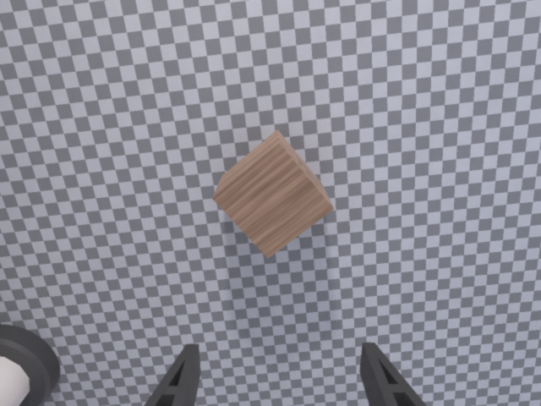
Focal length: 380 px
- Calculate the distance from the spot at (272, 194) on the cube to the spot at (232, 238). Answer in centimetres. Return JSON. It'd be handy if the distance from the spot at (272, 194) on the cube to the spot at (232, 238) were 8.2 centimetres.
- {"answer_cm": 8.5}
